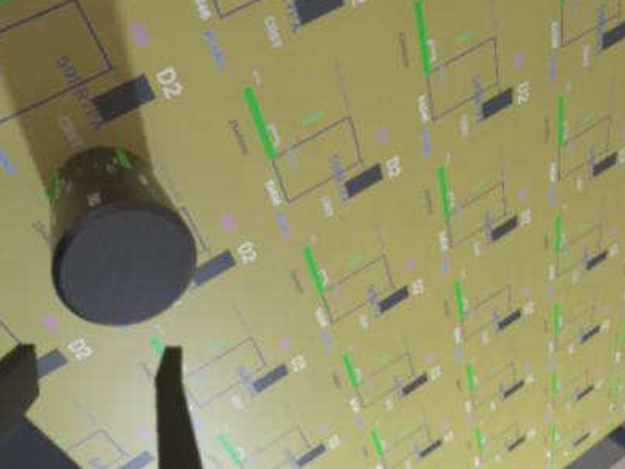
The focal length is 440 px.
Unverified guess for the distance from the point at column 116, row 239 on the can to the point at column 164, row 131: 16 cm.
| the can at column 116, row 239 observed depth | 20.3 cm |
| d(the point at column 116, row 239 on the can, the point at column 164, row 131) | 12.3 cm |
